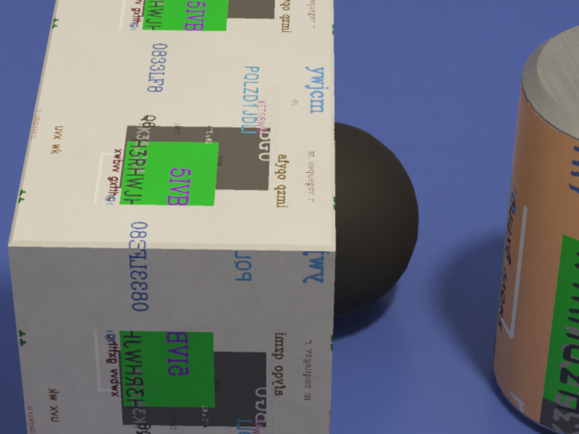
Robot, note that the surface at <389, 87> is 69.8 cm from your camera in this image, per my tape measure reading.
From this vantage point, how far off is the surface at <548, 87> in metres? 0.507 m
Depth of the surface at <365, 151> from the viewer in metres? 0.573 m
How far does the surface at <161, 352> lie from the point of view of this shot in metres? 0.344 m
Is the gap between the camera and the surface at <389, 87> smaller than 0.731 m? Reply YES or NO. YES
